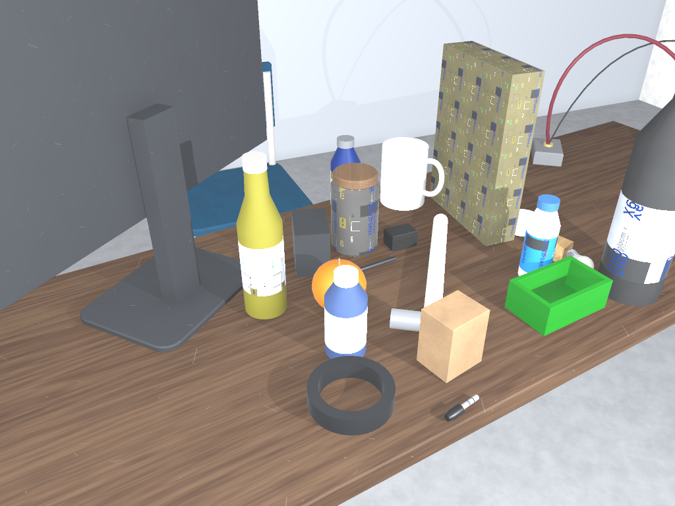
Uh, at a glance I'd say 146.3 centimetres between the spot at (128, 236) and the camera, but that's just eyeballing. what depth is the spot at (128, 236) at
Around 276.9 centimetres.
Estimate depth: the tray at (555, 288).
I'd say 88.5 centimetres.
